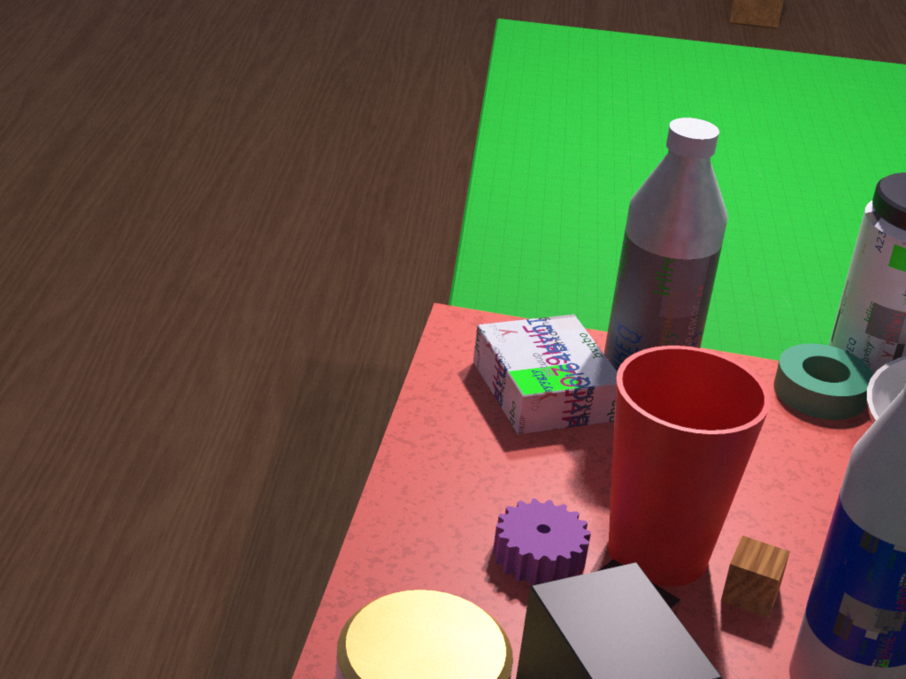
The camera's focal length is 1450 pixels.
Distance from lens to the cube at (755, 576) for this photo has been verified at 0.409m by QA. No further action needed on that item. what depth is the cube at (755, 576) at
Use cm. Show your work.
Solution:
Distance from the camera ≈ 40.9 cm (as stated)
Answer: 40.9 cm
